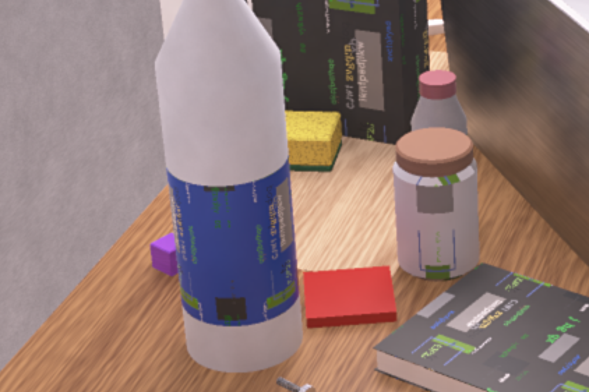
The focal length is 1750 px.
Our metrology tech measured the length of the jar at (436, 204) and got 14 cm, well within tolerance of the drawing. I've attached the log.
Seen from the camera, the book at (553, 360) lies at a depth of 144 cm.
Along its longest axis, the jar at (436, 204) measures 14 cm.
